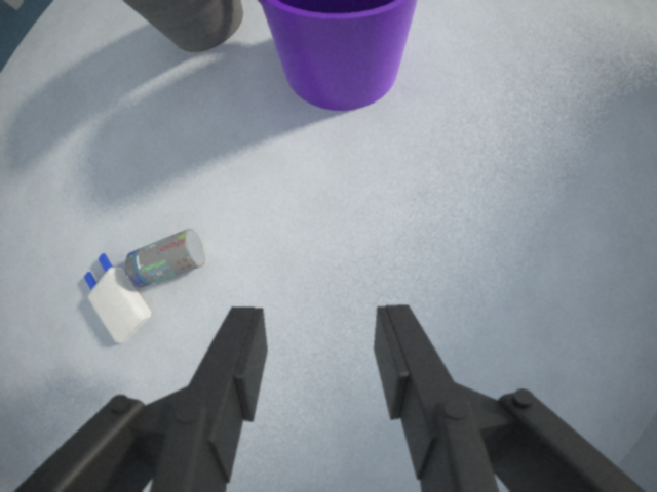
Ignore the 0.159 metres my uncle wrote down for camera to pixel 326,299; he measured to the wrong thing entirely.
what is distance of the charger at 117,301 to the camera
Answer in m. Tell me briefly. 0.194 metres.
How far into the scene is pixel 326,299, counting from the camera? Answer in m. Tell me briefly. The camera is 0.203 metres from pixel 326,299.
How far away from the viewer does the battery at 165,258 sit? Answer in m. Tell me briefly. The depth is 0.183 metres.
